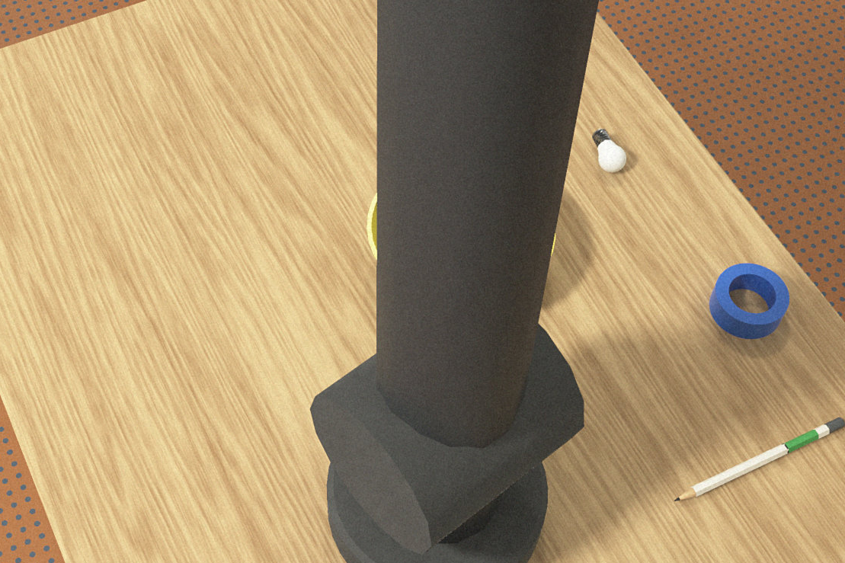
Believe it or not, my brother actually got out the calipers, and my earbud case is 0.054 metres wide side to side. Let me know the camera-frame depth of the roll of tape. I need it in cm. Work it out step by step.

Physical size ≈ 4.9 cm
Edges: (715, 284), (781, 317)
Apparent size = √((781 - 715)² + (317 - 284)²) = 74 px
Focal length ≈ 1330 px
Distance = focal length × physical size / apparent size = 1330 × 4.9 / 74 = 88.1 cm
